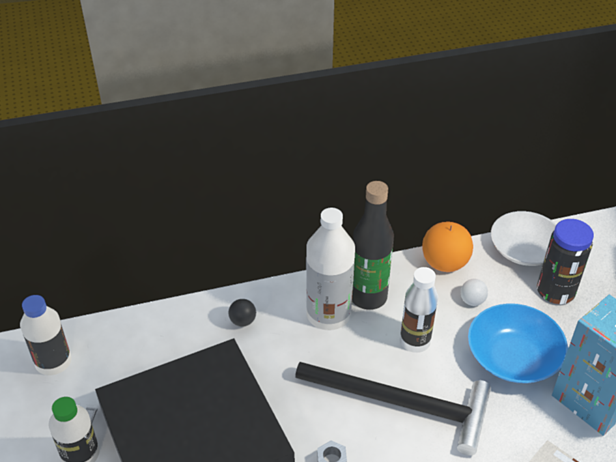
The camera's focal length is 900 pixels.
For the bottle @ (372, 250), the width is 0.05 meters.
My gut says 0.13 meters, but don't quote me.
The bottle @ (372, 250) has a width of 0.05 meters.
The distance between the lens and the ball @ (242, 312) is 1.35 meters.
